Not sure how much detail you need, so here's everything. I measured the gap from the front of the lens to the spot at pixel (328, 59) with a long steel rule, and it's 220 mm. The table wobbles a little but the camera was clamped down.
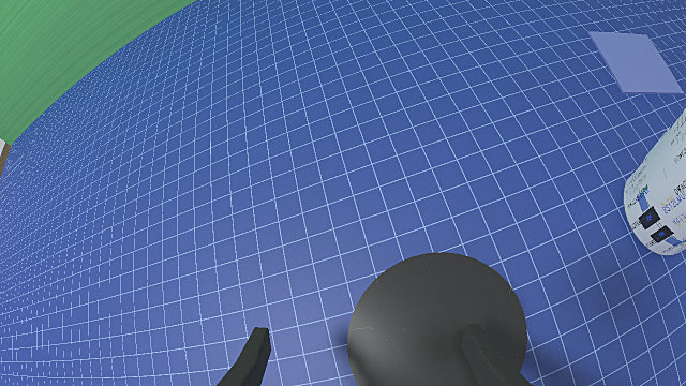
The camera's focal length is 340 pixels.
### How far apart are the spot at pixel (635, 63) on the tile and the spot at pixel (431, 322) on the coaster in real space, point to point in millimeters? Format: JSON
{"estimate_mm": 213}

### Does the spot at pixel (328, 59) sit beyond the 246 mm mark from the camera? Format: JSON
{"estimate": false}

